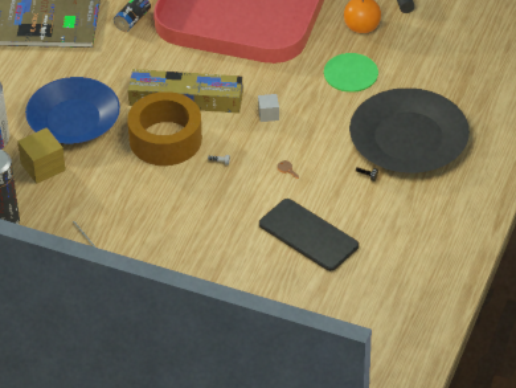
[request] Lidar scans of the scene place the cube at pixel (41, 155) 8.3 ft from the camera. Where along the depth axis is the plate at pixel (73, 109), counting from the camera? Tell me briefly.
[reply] Depth: 8.7 ft.
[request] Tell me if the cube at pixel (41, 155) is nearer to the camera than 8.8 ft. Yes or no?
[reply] Yes.
